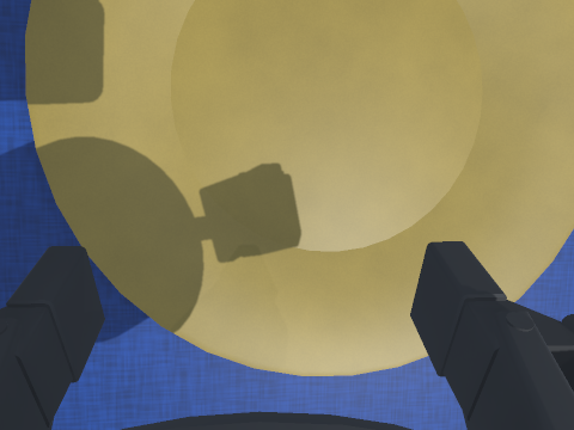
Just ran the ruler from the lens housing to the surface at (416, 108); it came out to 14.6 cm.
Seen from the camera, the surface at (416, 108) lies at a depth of 14.6 cm.
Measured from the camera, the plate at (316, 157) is 14.1 cm away.
